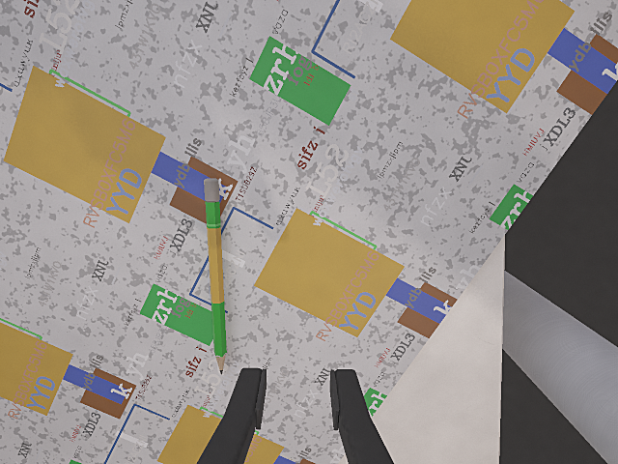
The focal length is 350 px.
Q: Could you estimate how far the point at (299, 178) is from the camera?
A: 0.225 meters
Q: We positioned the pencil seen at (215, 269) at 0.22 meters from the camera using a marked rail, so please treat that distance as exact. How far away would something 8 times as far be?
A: 1.76 meters
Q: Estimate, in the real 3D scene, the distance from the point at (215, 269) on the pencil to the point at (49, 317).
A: 0.125 meters
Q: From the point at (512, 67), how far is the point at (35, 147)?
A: 0.283 meters
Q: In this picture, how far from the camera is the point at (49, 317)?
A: 0.238 meters
